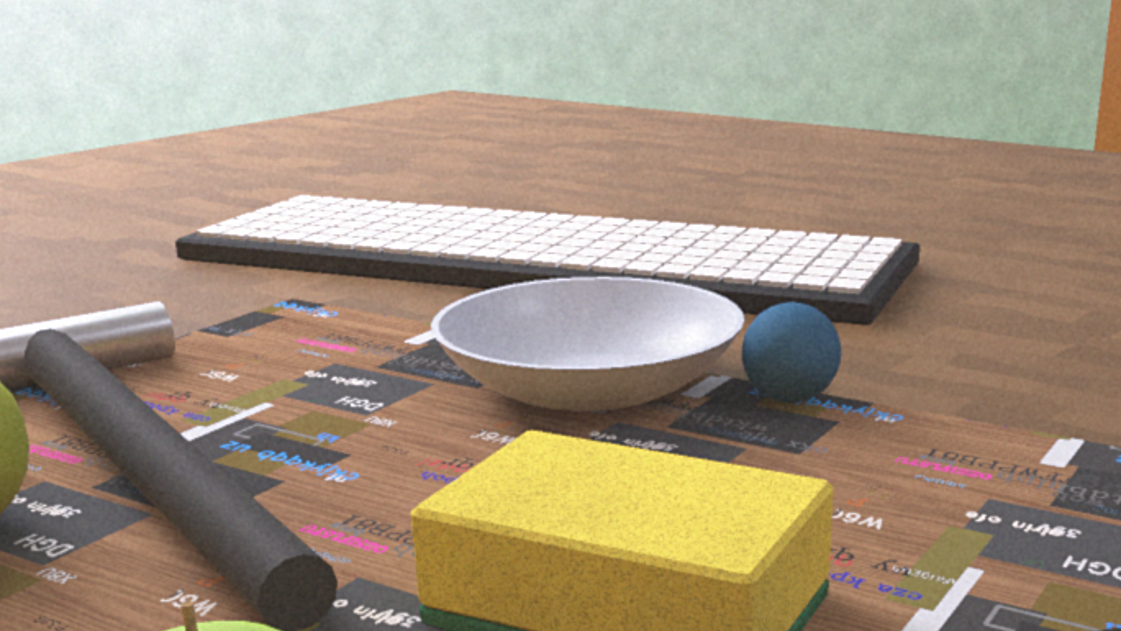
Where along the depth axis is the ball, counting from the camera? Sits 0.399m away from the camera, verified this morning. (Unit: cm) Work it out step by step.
Depth = 39.9 cm, as given
No estimate is needed, so the answer is 39.9 cm.
